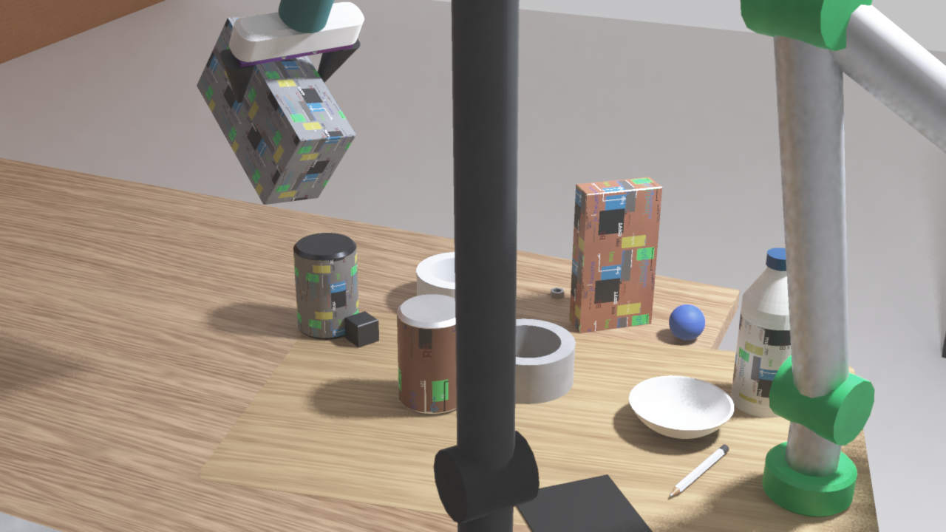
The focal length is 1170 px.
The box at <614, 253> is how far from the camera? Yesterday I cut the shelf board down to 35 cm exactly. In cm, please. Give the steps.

Actual size ~ 18.4 cm
Edges: (612, 328), (619, 180)
Apparent size = sqrt((619 - 612)**2 + (328 - 180)**2) = 148 px
Distance from the camera = focal length * actual size / apparent size = 1170 * 18.4 / 148 = 145.5 cm
